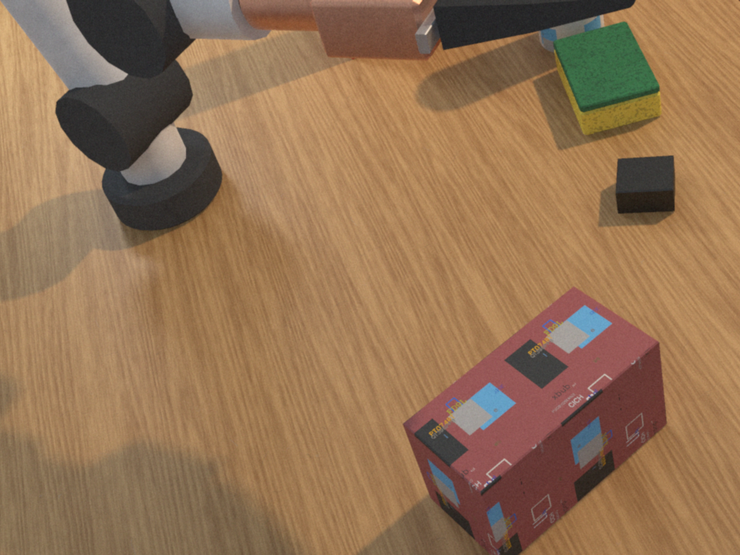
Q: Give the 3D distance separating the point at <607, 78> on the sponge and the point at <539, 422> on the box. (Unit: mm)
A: 349 millimetres.
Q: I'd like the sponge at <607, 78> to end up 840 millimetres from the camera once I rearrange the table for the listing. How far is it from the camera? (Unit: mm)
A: 827 millimetres.
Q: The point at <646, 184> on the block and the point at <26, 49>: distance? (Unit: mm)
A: 687 millimetres.
